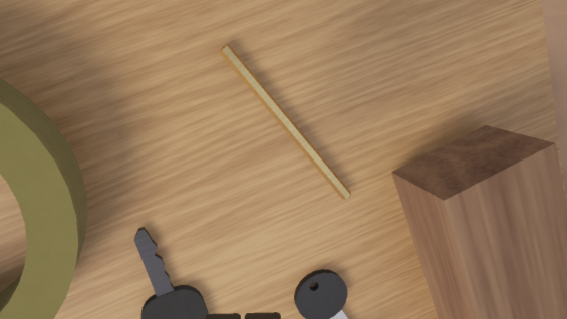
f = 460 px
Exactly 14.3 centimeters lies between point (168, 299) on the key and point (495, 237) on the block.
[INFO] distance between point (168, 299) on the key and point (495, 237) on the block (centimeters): 14.3
